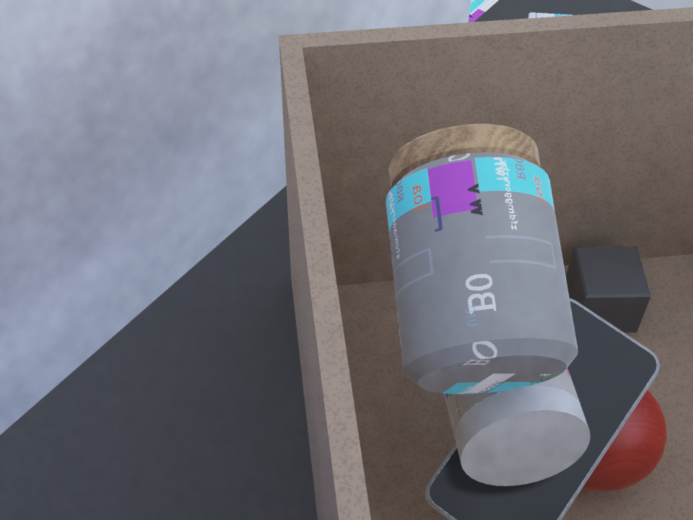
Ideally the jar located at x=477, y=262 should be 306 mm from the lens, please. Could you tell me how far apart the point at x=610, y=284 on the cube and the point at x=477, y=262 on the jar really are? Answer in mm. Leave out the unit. 265
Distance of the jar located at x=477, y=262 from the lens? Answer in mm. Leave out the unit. 444
